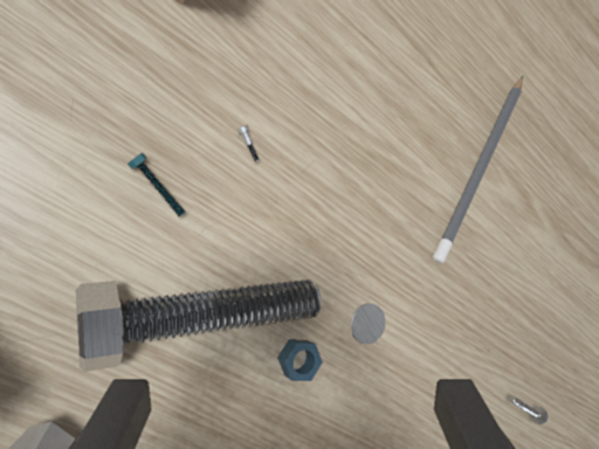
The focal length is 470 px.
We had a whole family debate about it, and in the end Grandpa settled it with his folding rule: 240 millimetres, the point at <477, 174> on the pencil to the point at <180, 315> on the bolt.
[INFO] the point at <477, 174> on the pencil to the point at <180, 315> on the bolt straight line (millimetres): 240
